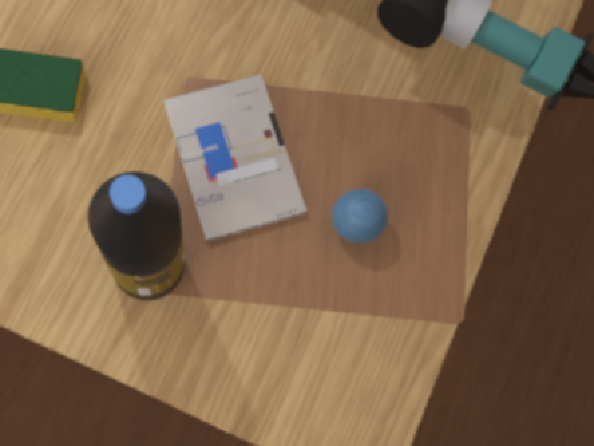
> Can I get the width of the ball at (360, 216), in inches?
2.5 inches
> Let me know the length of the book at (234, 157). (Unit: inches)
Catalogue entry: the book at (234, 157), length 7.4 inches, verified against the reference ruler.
7.4 inches
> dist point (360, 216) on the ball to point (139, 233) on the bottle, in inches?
12.7 inches
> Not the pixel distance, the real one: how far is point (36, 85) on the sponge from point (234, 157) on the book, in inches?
10.2 inches
